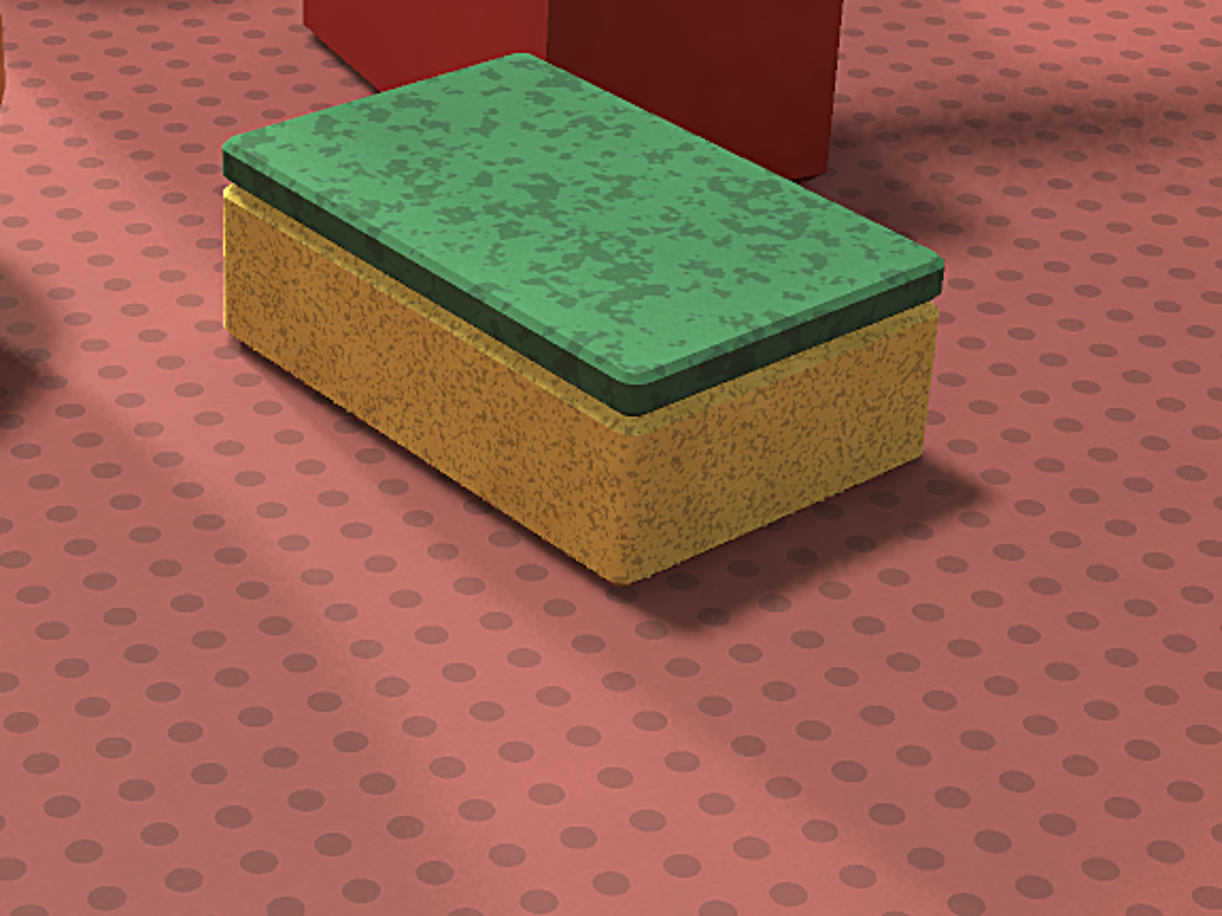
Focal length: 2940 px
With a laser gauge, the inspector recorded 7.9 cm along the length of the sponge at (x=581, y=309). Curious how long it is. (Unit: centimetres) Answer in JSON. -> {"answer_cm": 7.9}
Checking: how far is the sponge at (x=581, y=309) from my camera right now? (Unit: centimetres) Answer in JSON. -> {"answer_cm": 28.8}
